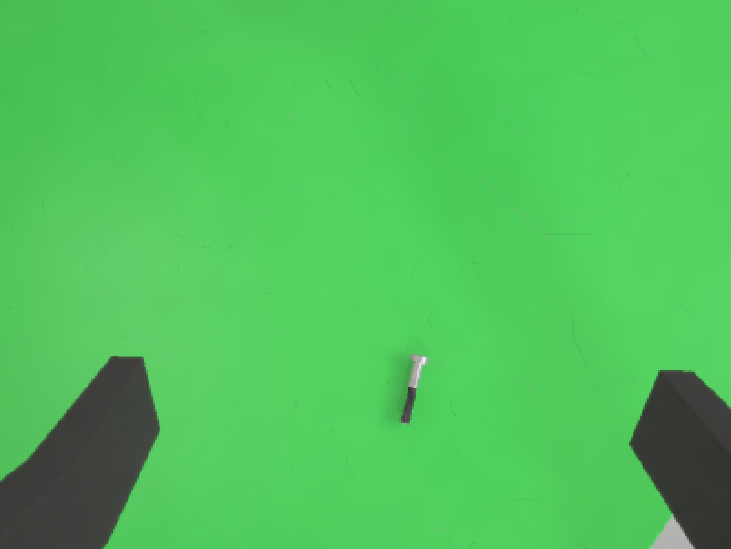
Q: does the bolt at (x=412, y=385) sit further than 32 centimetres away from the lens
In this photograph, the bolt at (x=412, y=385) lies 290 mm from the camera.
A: no
